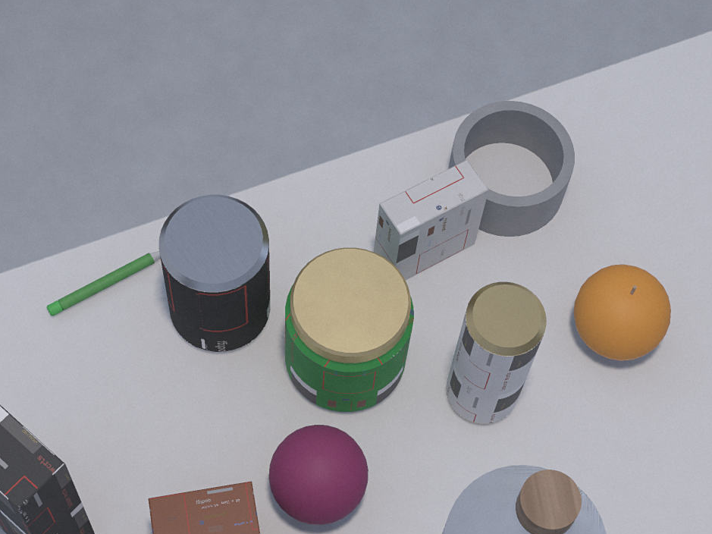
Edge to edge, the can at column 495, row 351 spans 5.1 centimetres.
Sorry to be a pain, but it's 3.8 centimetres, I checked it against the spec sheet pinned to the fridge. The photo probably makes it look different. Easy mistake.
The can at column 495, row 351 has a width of 3.8 centimetres.
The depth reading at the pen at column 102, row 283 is 79.4 centimetres.
